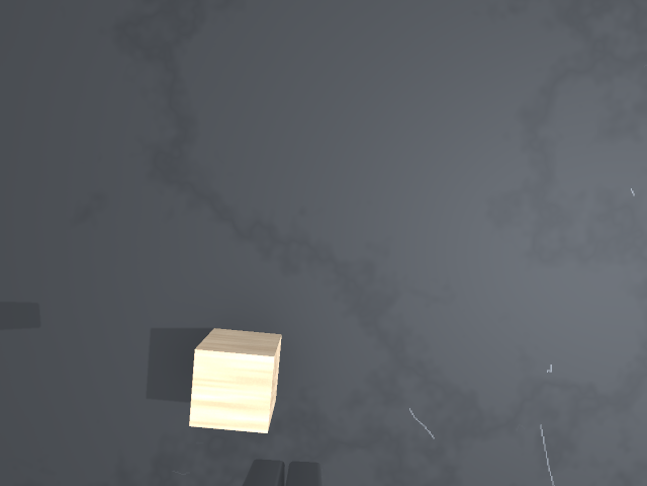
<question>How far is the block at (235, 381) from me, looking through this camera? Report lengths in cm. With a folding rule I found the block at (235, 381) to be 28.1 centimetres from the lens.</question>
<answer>28.1 cm from the camera.</answer>
